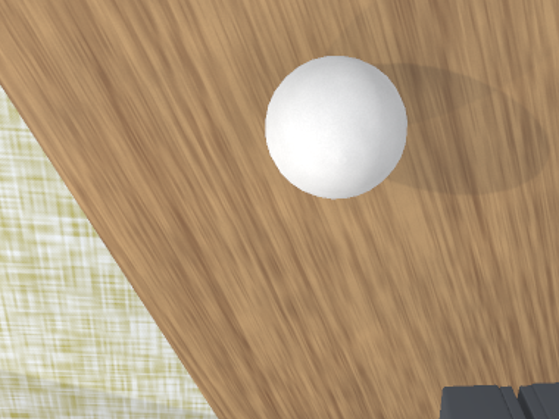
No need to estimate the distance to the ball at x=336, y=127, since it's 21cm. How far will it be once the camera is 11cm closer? 10cm
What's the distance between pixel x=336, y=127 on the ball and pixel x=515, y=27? 10cm
